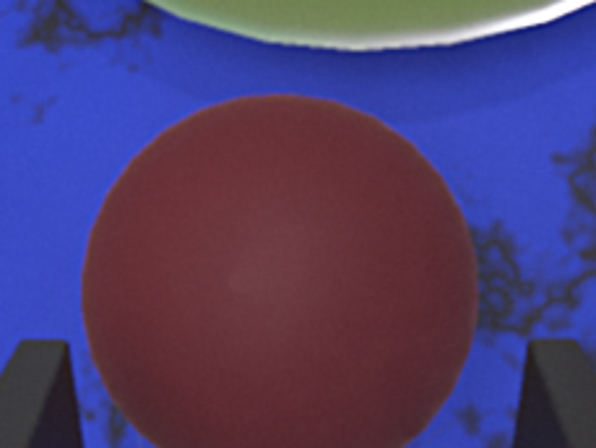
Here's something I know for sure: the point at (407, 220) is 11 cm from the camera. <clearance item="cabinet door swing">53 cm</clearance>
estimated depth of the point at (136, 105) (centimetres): 17
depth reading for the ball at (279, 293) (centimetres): 10
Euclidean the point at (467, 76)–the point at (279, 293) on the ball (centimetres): 7
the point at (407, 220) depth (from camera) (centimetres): 11
